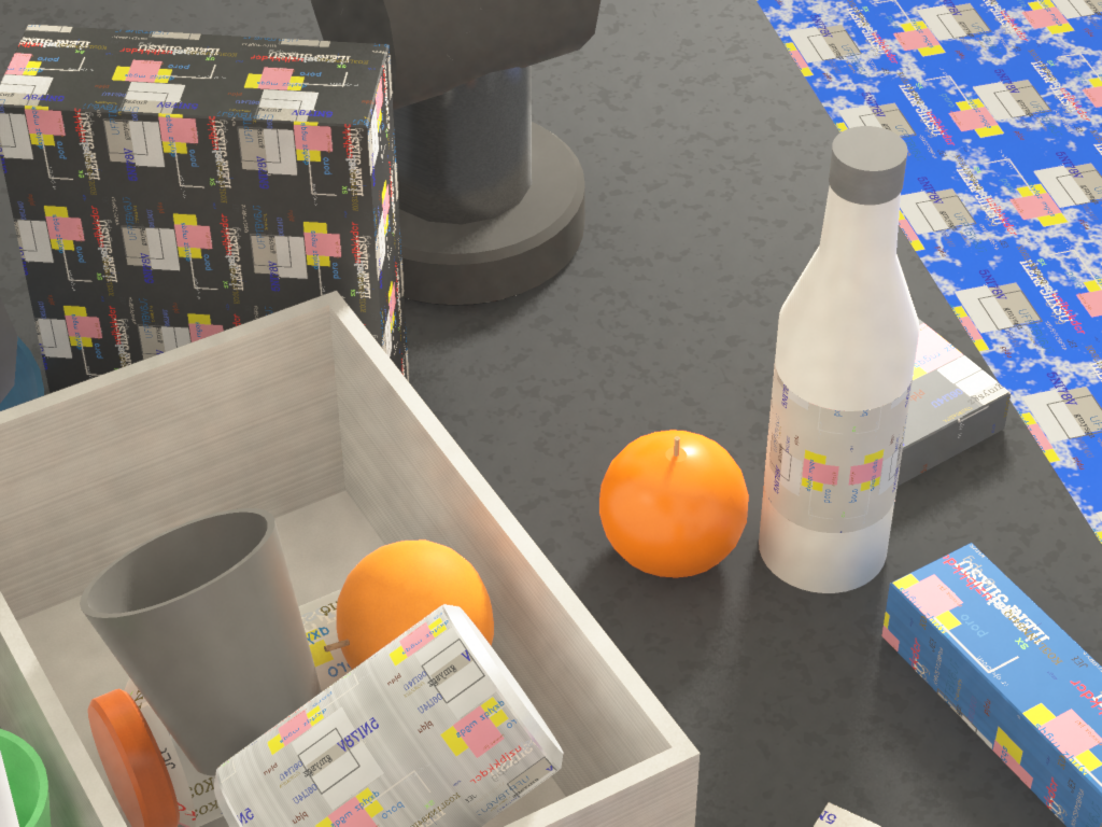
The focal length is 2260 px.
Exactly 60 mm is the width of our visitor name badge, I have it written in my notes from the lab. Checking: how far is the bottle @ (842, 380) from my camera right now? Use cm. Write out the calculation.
Actual span ≈ 5.8 cm
Edge pixels: (776, 352), (913, 366)
Span in the image = √((913 − 776)² + (366 − 352)²) = 138 px
Distance from the camera = focal length × actual span / span in the image = 2260 × 5.8 / 138 = 95.0 cm
